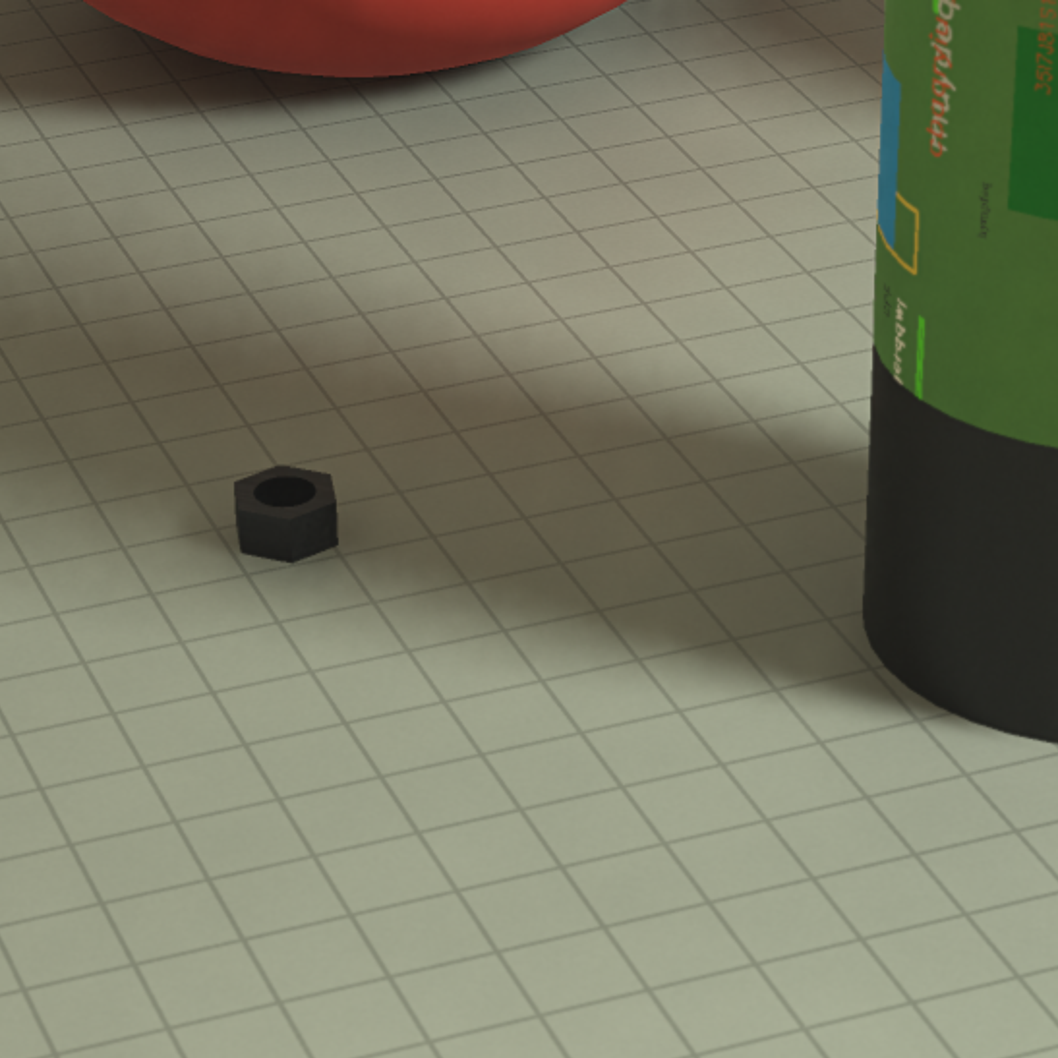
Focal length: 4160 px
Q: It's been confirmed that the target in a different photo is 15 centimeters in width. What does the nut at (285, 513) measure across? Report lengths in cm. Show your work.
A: Depth ≈ 54.0 cm
Opposite edges: (237, 516), (336, 510)
Apparent size = √((336 − 237)² + (516 − 510)²) = 99 px
Physical size = depth × apparent size ÷ focal length = 54.0 × 99 ÷ 4160 = 1.3 cm
